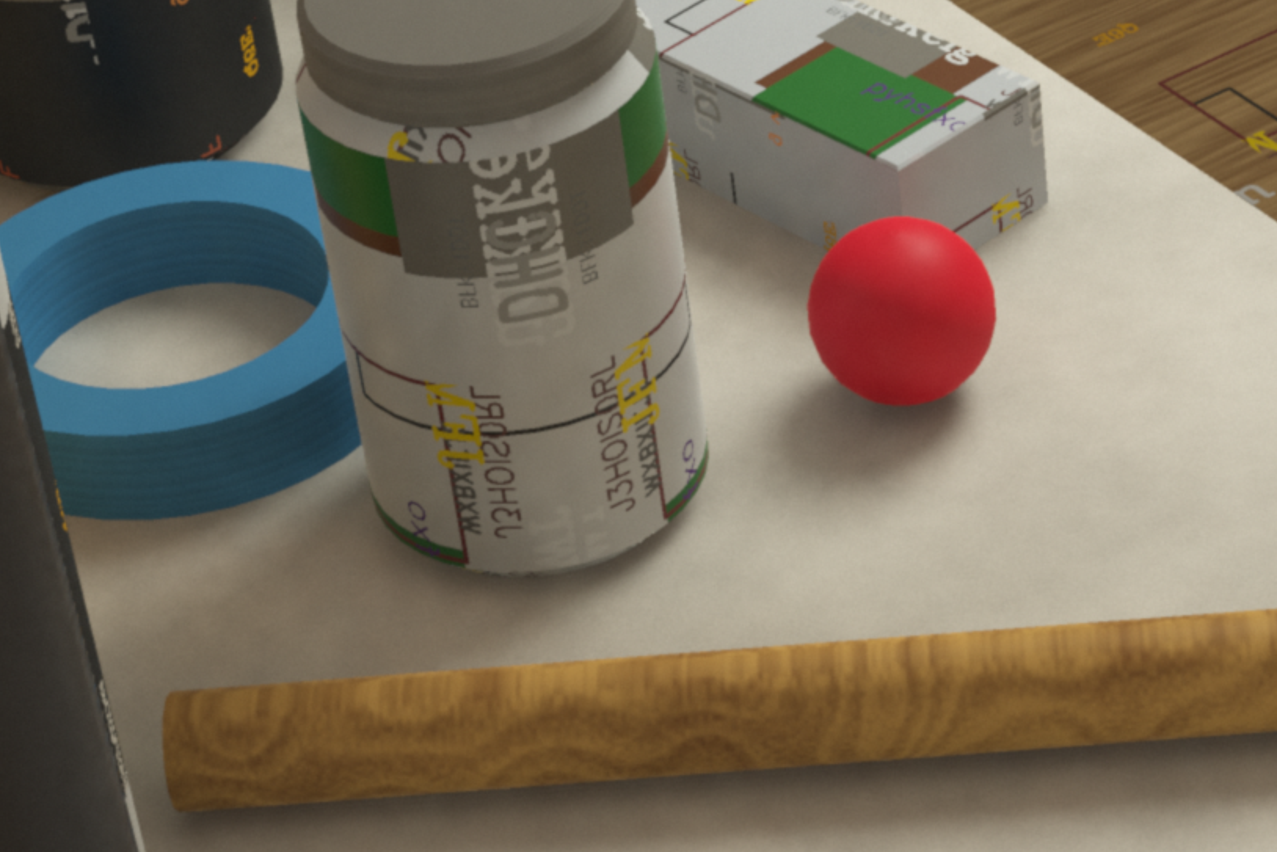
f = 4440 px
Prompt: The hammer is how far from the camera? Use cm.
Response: roughly 89.5 cm

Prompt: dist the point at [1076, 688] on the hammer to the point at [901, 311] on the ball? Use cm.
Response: roughly 12.3 cm

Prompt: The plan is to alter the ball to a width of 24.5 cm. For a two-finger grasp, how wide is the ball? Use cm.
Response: roughly 4.2 cm

